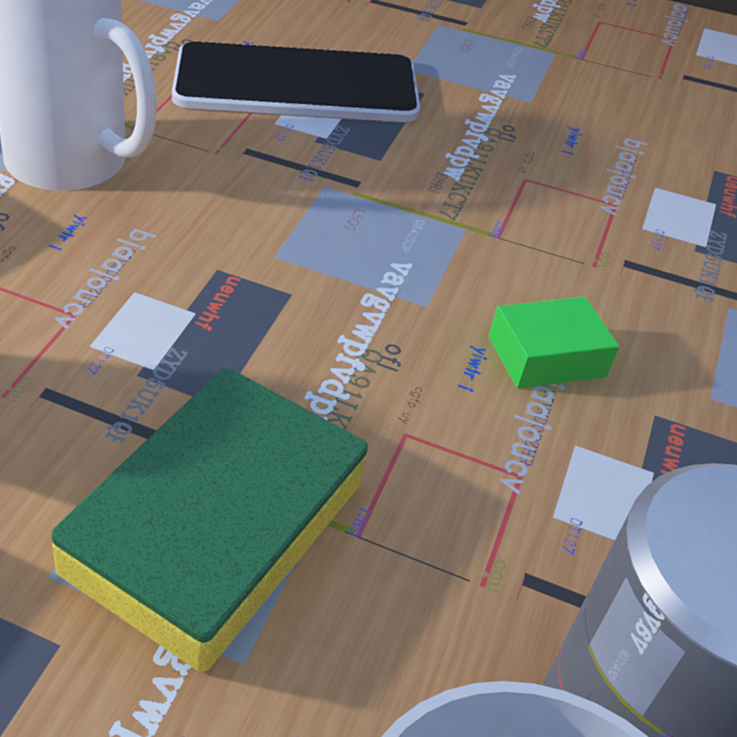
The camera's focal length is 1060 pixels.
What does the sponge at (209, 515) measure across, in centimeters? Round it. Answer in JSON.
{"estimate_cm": 8}
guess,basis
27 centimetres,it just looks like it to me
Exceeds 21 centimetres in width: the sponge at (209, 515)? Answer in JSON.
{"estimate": false}
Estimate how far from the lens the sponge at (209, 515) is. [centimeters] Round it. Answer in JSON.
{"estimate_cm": 40}
